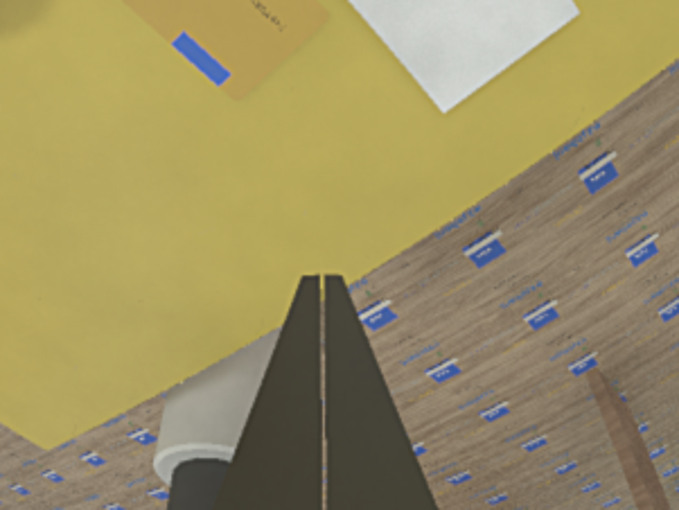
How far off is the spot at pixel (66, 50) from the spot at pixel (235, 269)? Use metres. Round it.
~0.13 metres
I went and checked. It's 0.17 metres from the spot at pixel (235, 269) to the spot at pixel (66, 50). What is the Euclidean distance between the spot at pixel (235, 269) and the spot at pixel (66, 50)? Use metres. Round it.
0.17 metres
